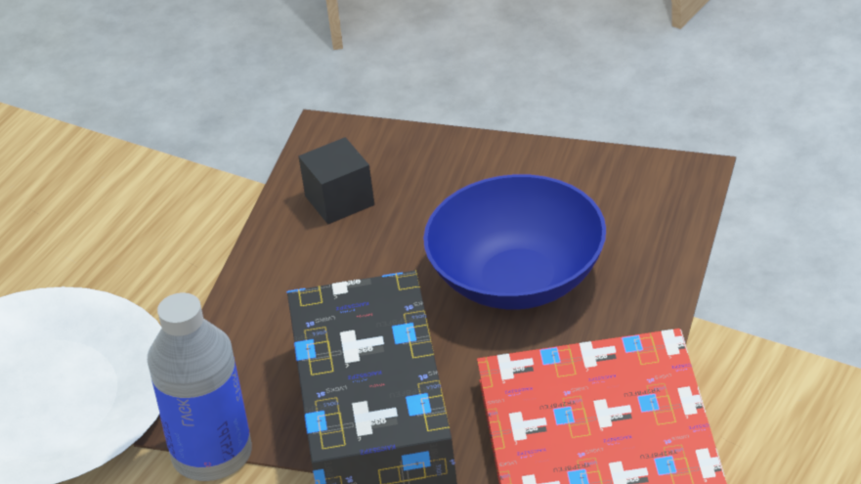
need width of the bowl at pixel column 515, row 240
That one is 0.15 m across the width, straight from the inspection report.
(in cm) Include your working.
True span ≈ 15.0 cm (your figure)
Answer: 15.0 cm
